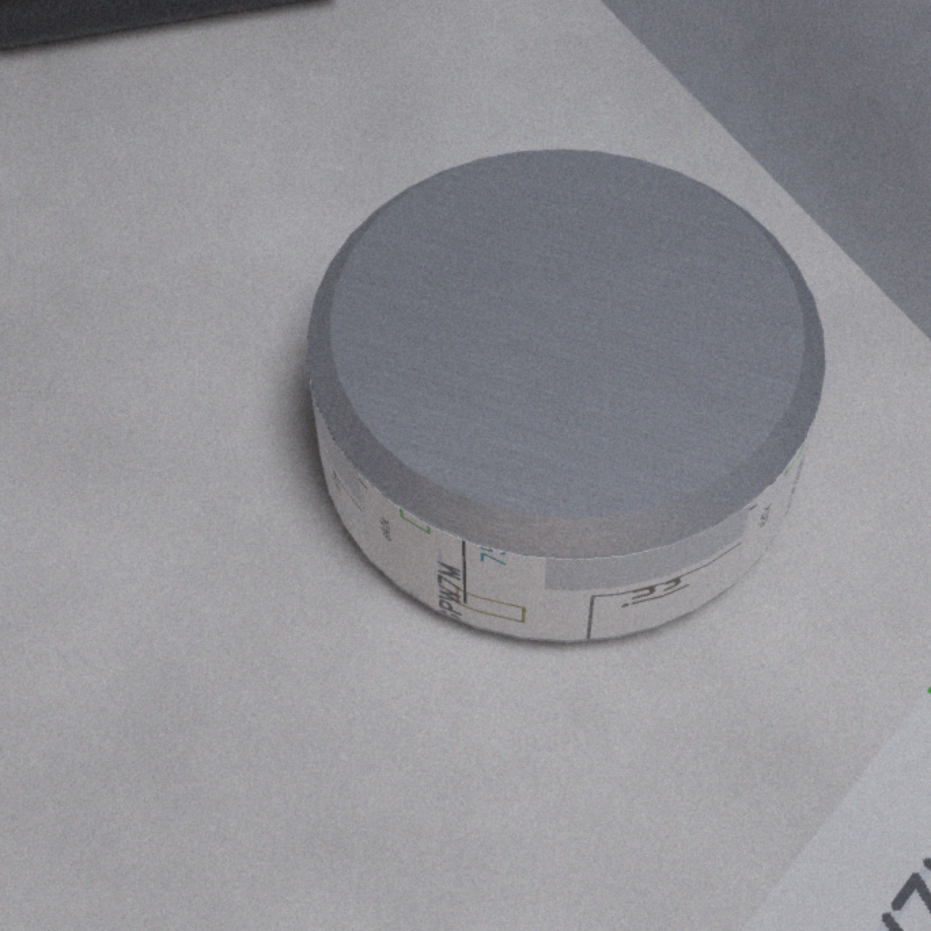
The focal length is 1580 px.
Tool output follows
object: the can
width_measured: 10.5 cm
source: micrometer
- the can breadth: 10.5 cm
